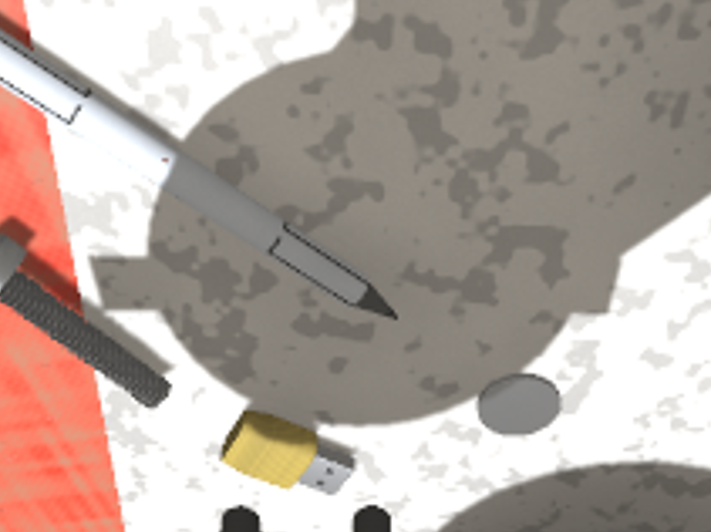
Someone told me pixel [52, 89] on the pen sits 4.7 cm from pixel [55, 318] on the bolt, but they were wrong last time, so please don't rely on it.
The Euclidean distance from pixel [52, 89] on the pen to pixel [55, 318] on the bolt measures 4.8 cm.
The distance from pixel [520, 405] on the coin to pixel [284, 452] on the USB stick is 5.8 cm.
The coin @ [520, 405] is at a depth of 18.3 cm.
